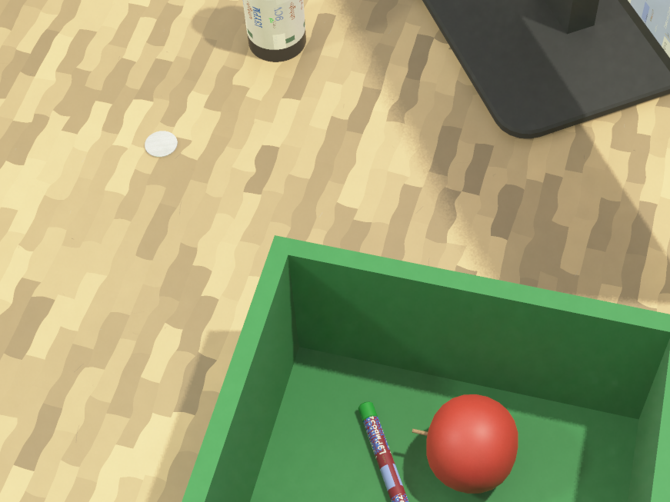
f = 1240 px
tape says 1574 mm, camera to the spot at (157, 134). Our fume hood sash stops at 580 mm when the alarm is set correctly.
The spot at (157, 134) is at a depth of 1574 mm.
